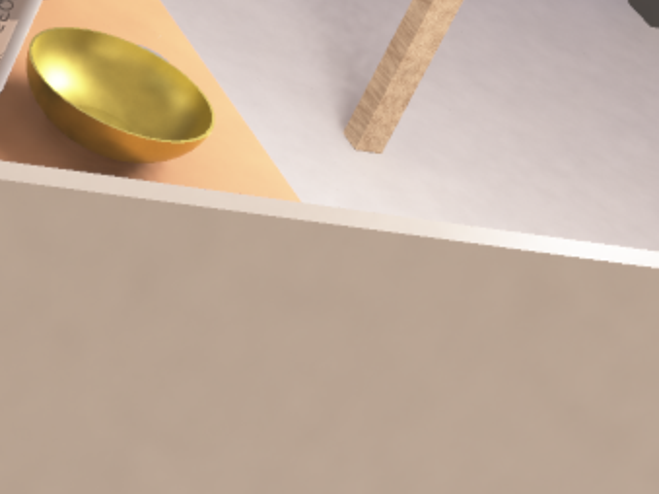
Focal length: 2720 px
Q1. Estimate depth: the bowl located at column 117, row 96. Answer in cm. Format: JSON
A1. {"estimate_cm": 246}

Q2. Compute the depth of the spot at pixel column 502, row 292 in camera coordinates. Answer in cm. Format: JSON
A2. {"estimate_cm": 178}

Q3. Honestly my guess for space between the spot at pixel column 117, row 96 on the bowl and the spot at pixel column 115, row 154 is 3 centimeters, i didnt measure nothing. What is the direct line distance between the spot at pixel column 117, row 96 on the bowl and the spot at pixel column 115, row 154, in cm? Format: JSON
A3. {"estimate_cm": 13}

